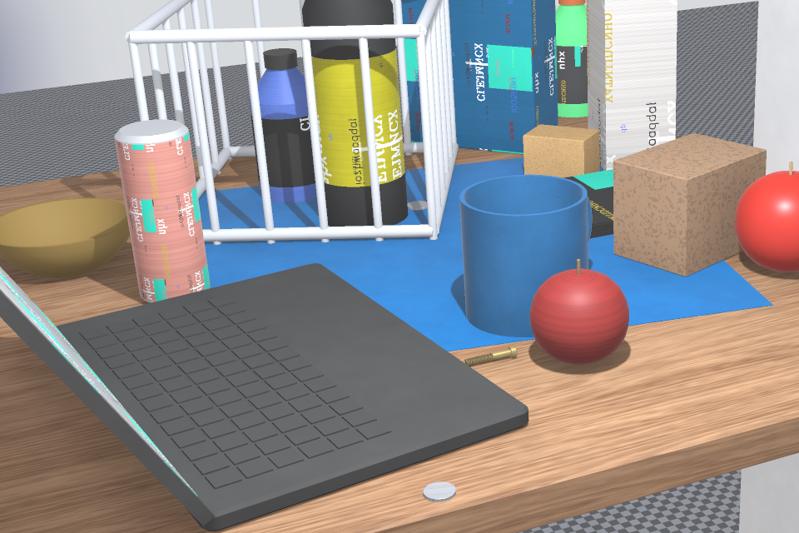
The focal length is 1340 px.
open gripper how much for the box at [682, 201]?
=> ~99 millimeters
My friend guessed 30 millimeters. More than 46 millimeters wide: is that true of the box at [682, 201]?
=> Yes
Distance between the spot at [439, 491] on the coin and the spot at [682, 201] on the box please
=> ~364 millimeters
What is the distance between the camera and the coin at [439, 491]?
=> ~764 millimeters
